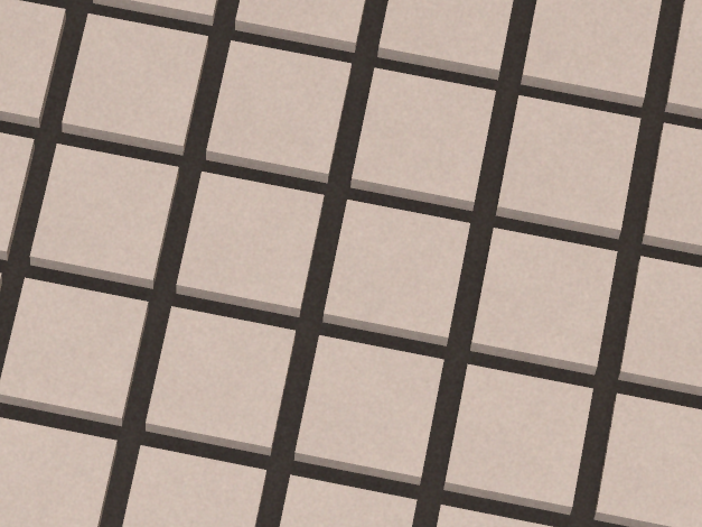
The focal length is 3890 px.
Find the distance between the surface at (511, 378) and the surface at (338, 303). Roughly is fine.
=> 1 inch
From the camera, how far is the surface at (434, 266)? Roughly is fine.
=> 19 inches
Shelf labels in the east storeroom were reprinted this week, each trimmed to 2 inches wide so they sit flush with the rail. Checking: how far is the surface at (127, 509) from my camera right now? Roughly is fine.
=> 19 inches
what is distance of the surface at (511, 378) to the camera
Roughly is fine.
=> 19 inches
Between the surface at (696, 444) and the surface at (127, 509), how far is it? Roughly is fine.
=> 3 inches
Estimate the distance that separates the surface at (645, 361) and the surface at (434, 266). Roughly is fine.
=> 1 inch
